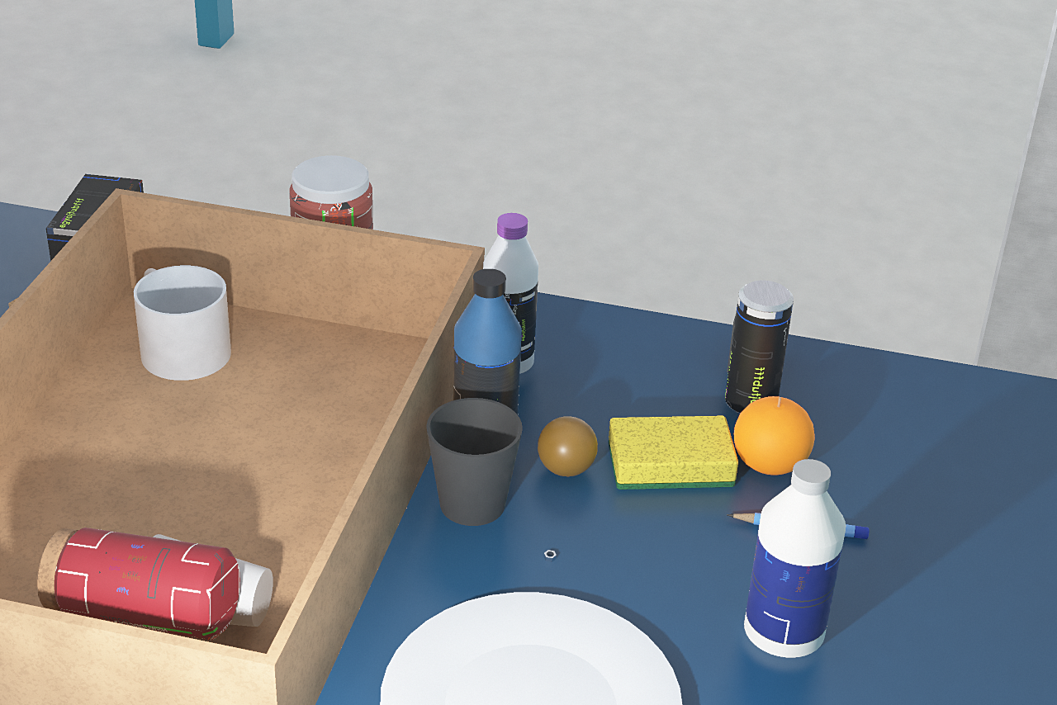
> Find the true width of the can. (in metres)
Roughly 0.05 m
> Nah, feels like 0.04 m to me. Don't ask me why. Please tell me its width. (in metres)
Roughly 0.05 m
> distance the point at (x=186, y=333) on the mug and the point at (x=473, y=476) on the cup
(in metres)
Roughly 0.36 m
